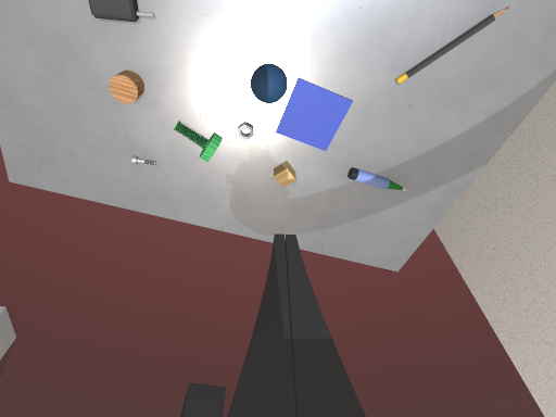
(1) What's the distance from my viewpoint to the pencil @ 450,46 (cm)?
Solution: 35.2 cm
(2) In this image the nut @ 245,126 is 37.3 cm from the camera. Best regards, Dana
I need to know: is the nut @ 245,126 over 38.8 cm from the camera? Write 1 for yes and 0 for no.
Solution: 0
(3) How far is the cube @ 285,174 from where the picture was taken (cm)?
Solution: 39.9 cm
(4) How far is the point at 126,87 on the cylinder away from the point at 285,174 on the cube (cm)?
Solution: 20.2 cm
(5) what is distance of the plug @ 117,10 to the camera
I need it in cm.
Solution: 29.6 cm
